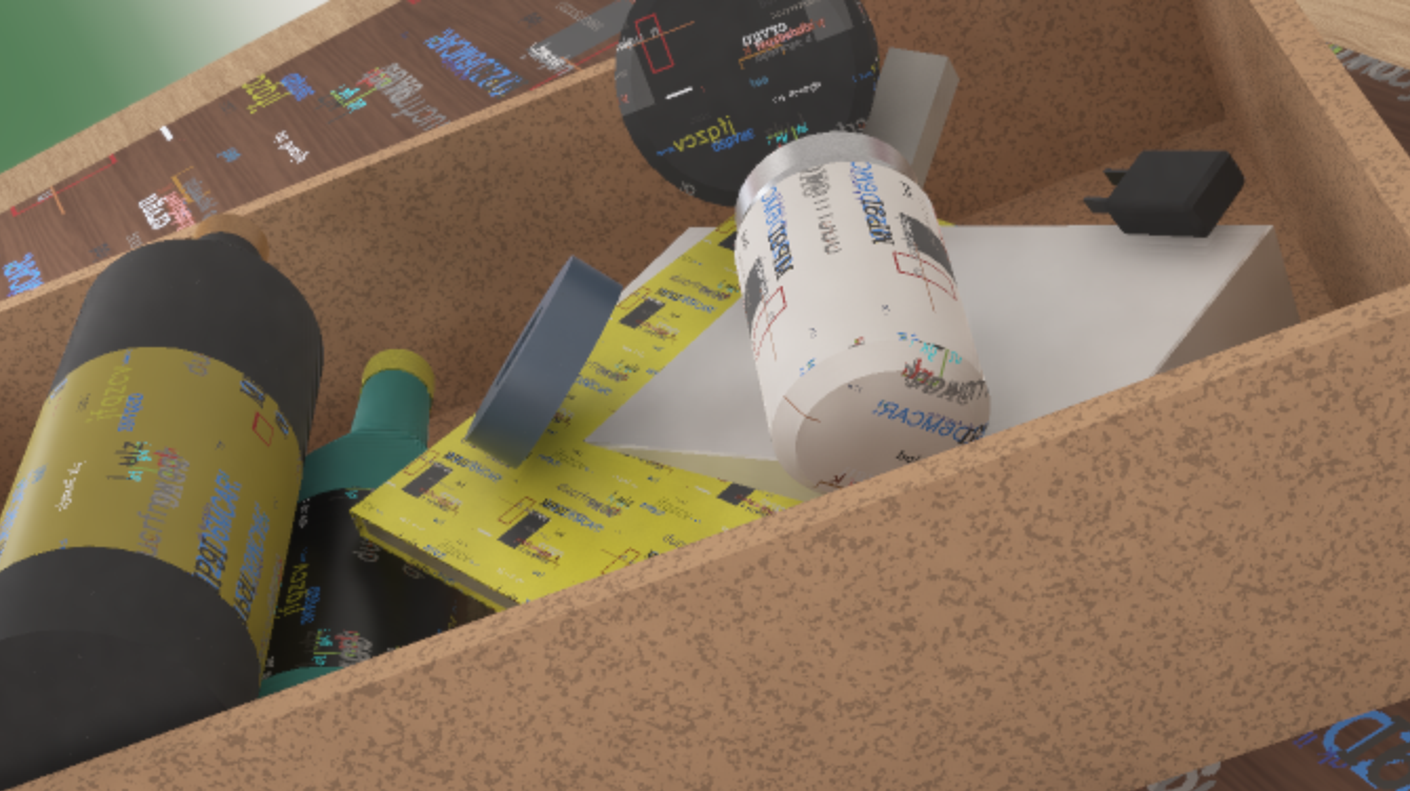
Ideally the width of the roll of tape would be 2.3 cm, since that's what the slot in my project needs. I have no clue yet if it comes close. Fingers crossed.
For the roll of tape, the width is 2.2 cm.
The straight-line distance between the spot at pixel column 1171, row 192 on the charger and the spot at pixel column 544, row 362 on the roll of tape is 20.6 cm.
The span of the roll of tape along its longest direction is 6.8 cm.
